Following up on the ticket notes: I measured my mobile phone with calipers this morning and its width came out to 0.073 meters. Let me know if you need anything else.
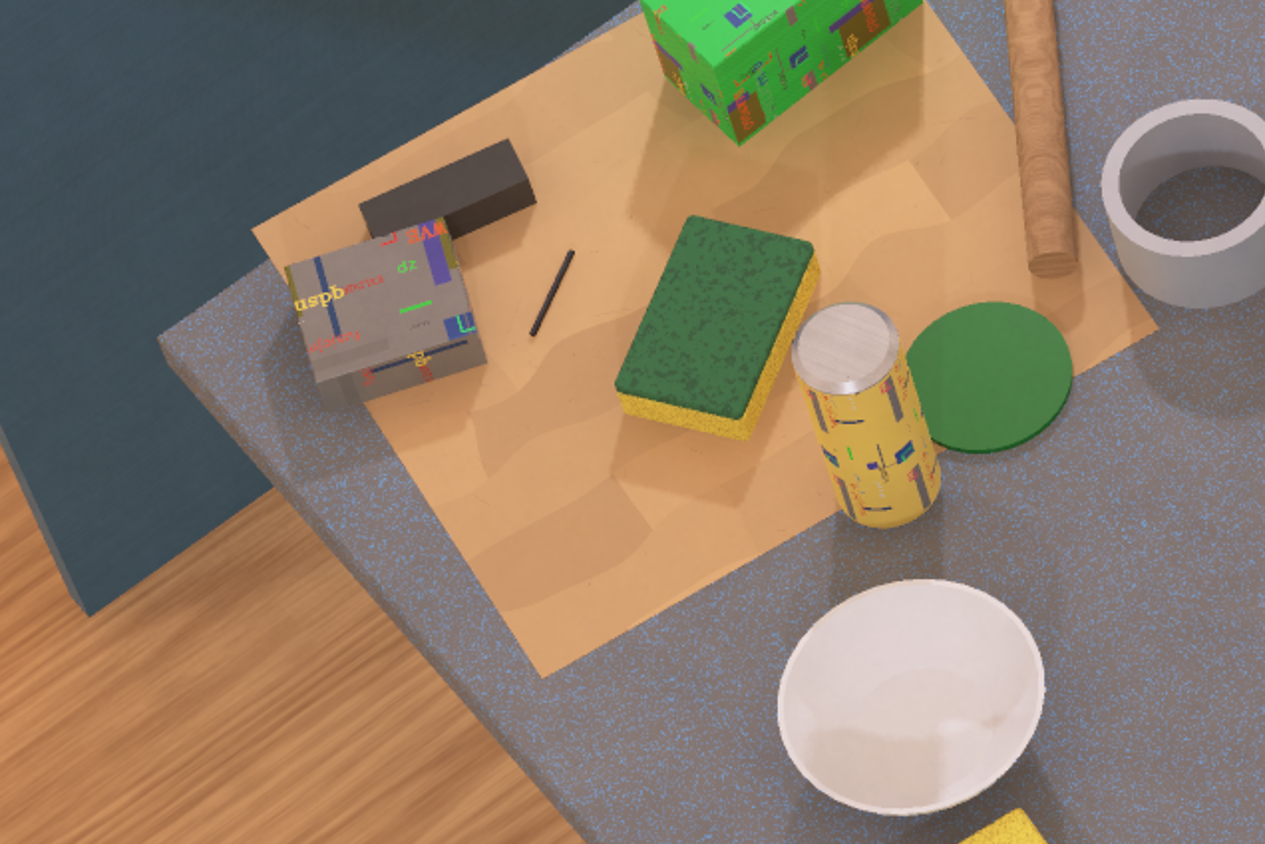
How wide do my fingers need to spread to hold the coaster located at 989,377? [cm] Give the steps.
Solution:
Depth ≈ 491.5 cm
Edge pixels: (920, 398), (1068, 352)
Size in pixels = sqrt((1068 - 920)^2 + (398 - 352)^2) = 155 px
Focal length ≈ 9880 px
Real size = depth * size in pixels / focal length = 491.5 * 155 / 9880 = 7.7 cm
